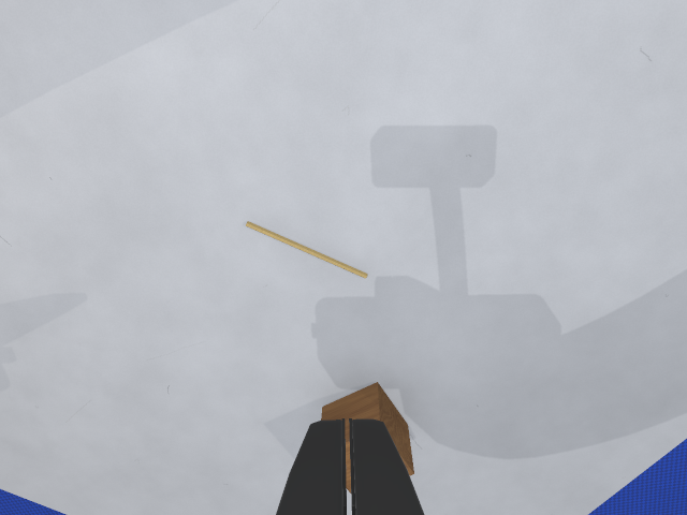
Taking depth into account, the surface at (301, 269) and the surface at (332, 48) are 12.2 centimeters apart.
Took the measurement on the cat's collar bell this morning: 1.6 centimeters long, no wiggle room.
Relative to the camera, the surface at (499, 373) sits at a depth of 30.4 centimeters.
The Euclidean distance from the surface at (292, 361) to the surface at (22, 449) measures 22.4 centimeters.
